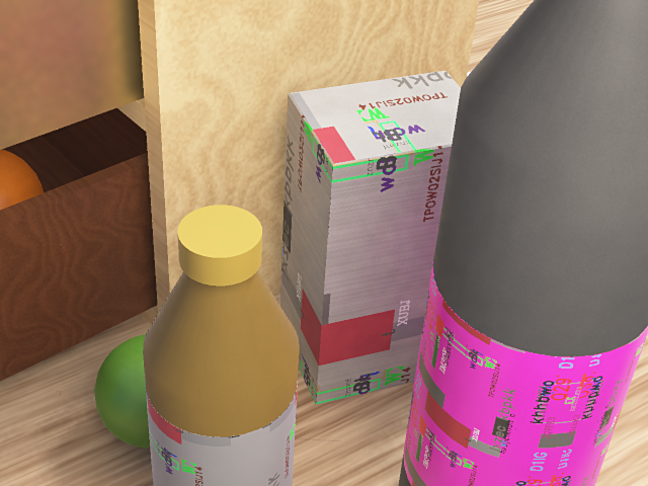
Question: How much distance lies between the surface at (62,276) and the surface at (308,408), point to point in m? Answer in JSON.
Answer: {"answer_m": 0.146}

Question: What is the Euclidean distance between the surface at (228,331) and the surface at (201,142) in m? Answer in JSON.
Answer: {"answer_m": 0.164}

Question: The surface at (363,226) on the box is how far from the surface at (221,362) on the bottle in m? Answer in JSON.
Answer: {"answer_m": 0.133}

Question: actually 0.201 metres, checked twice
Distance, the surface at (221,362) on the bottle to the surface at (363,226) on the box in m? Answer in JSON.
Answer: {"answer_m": 0.201}

